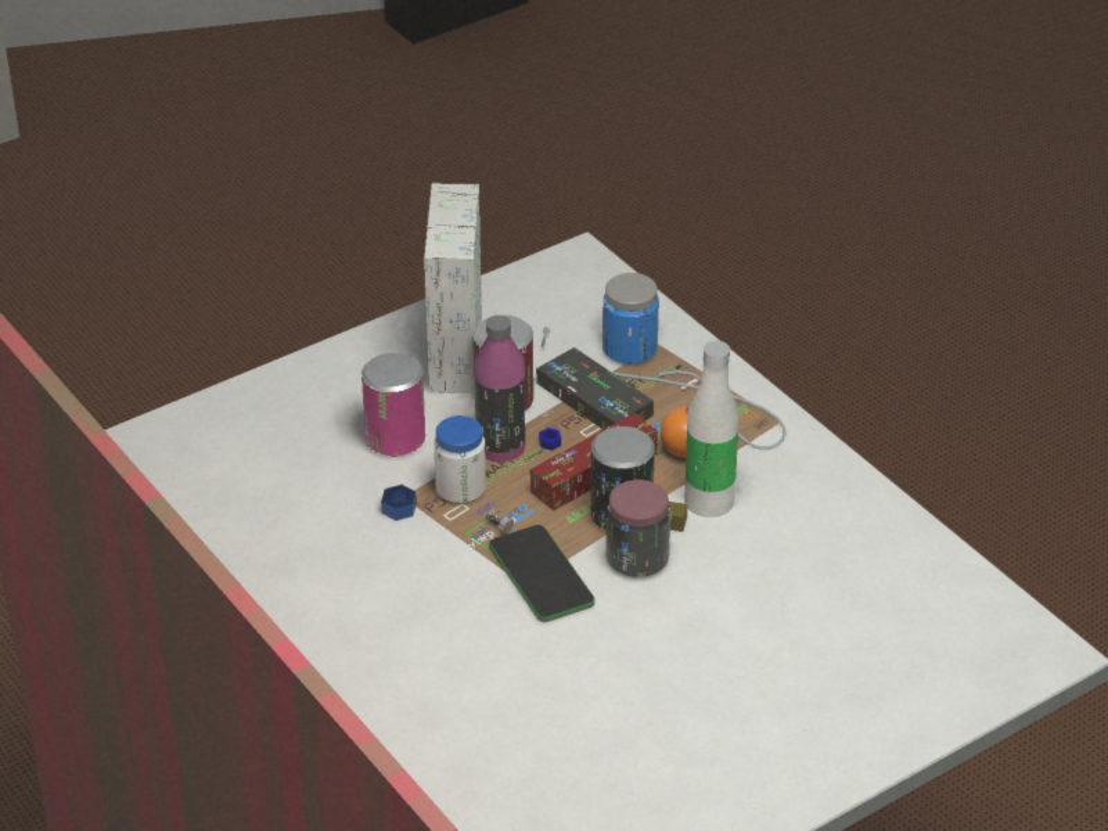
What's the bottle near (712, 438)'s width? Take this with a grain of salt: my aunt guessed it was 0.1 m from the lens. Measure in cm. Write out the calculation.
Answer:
Distance from the camera ≈ 305.4 cm
Opposite edges: (687, 428), (736, 430)
Size in pixels = √((736 - 687)² + (430 - 428)²) = 49 px
Focal length ≈ 2630 px
Physical size = distance from the camera · size in pixels / focal length = 305.4 · 49 / 2630 = 5.7 cm
